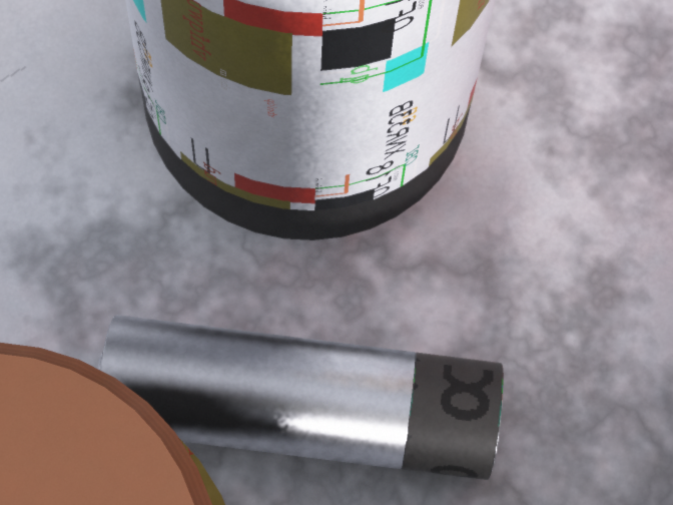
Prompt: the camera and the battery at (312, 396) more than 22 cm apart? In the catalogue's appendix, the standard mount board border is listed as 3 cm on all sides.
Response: yes

